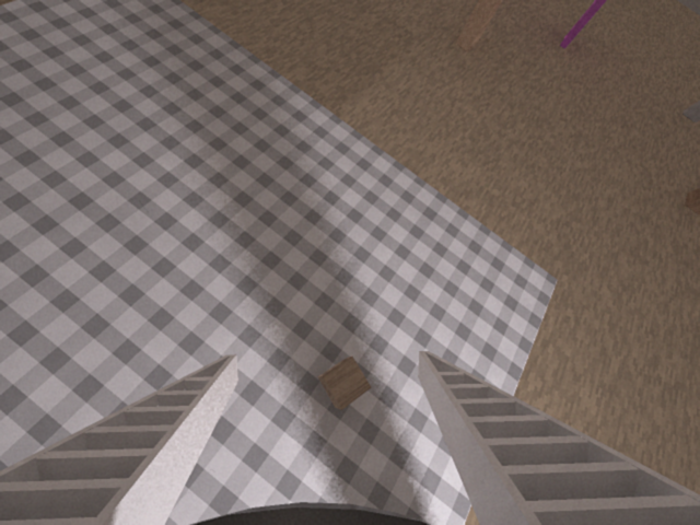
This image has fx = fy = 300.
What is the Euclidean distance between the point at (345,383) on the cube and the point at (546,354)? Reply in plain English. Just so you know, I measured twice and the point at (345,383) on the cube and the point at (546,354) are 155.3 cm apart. I get 155.3 cm.
